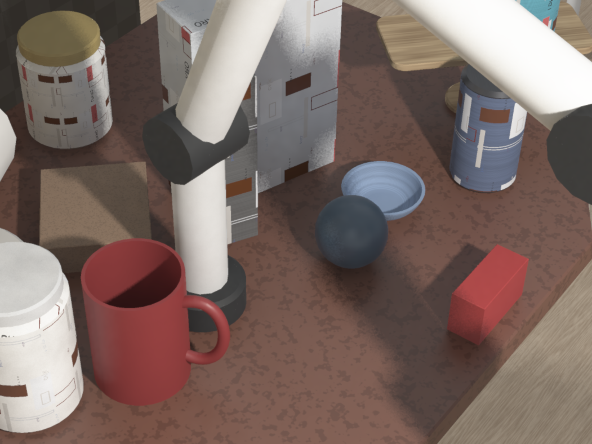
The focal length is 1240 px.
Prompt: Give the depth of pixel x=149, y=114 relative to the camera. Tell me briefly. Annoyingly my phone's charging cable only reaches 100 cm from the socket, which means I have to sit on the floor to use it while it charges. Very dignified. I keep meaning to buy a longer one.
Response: Approximately 131.2 cm.

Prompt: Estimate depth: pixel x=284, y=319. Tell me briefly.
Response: 109.4 cm.

